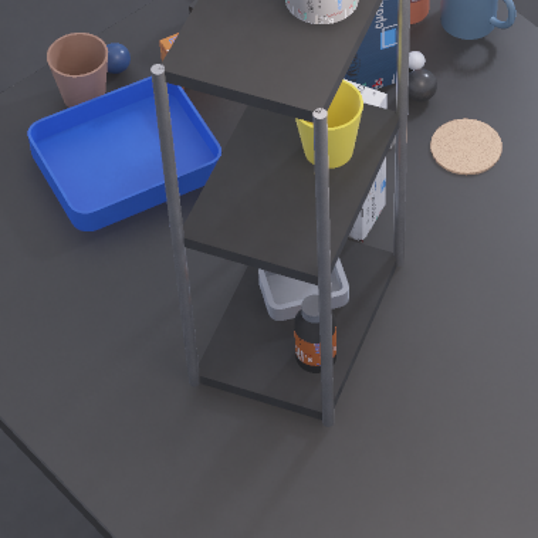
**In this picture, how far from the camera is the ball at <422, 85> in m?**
2.57 meters

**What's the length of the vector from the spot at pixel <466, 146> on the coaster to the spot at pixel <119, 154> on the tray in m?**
0.44 meters

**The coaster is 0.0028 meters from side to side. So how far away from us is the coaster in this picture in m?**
2.55 meters

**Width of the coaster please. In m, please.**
0.0028 meters can't be right. It looks like about 0.09 meters.

